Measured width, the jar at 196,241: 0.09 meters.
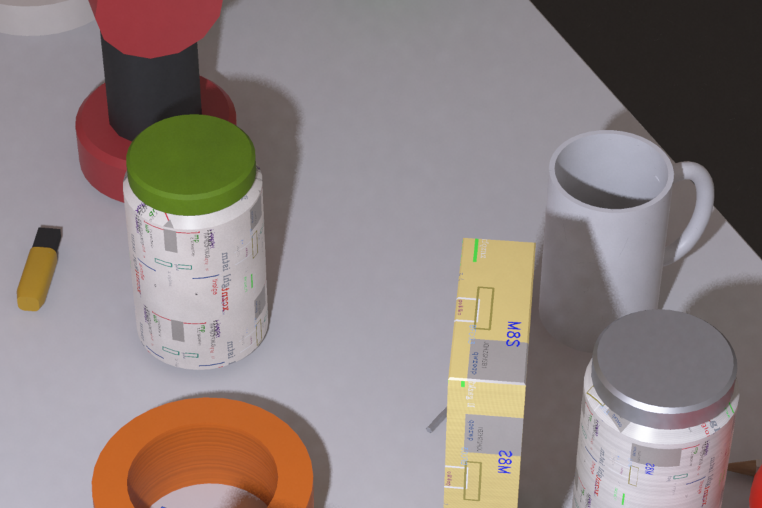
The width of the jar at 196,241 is 0.09 meters.
